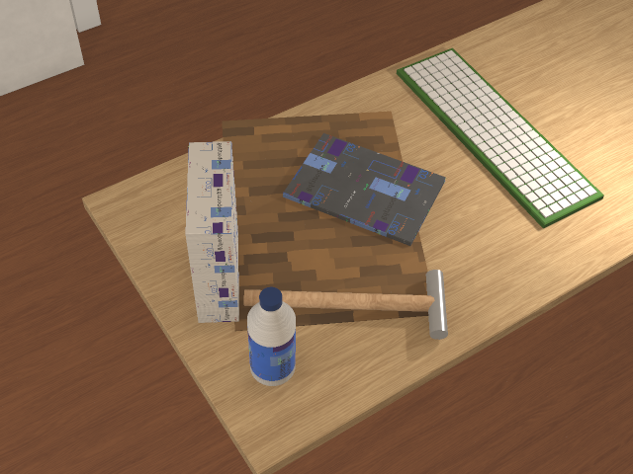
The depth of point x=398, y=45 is 2861 mm.
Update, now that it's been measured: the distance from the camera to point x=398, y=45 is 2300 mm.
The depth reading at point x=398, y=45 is 2300 mm.
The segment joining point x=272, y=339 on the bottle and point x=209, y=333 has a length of 147 mm.
